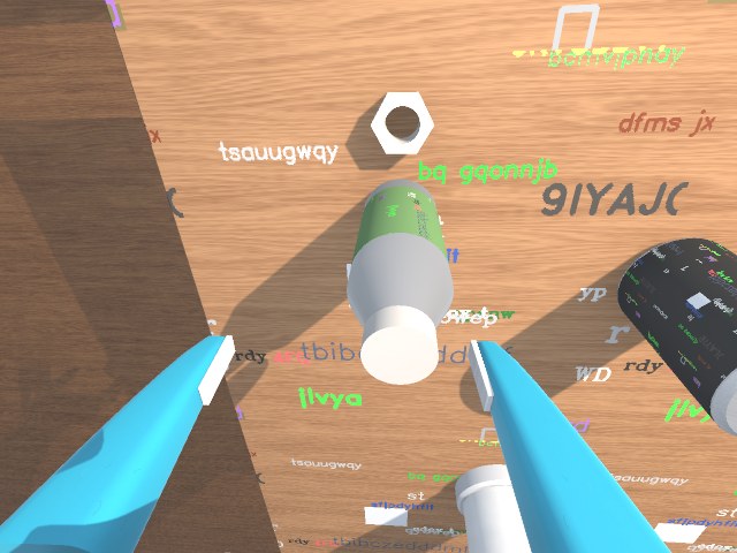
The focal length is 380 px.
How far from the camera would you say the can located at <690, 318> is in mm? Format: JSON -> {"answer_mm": 217}
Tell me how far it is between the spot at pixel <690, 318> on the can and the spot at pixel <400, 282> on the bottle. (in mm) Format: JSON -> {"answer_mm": 180}
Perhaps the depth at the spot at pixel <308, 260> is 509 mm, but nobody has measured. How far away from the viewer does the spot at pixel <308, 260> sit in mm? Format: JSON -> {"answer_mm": 294}
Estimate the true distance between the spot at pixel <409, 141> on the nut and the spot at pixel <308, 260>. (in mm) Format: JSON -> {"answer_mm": 119}
